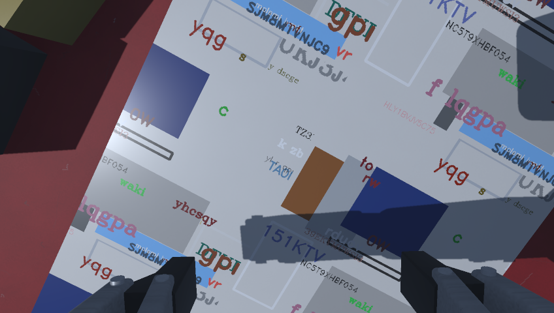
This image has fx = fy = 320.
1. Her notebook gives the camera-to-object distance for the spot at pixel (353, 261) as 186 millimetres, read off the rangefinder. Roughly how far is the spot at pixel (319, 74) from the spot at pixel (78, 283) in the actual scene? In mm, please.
189 millimetres
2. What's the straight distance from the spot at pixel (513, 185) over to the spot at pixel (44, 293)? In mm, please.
282 millimetres
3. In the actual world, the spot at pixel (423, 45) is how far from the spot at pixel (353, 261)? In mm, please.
125 millimetres
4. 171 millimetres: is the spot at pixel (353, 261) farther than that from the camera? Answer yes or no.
Yes
